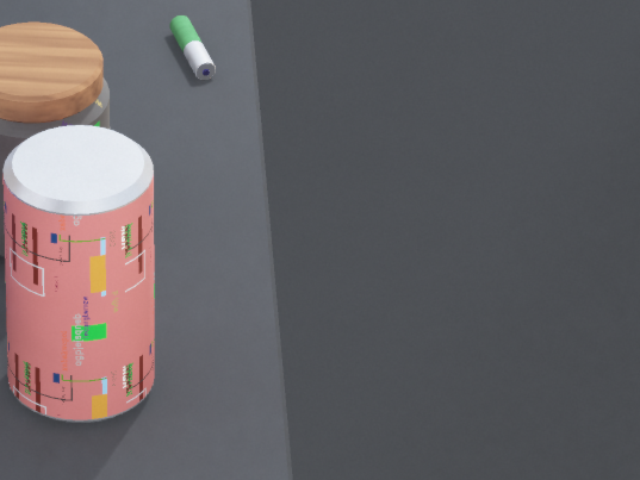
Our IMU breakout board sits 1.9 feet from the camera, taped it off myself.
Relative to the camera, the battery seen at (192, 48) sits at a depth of 8.6 feet.
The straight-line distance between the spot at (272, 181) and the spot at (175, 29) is 4.7 feet.
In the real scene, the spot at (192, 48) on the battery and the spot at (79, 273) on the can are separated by 1 foot, point to point.
